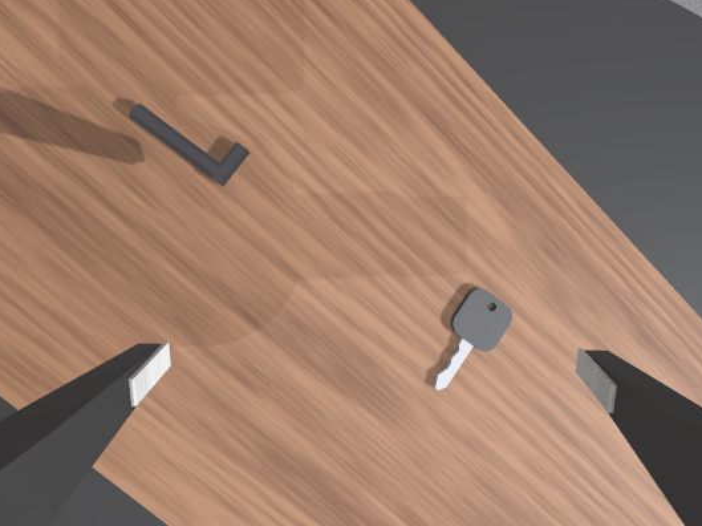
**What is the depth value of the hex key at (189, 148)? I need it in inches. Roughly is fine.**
8 in

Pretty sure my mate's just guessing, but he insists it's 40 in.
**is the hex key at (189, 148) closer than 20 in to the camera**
Yes

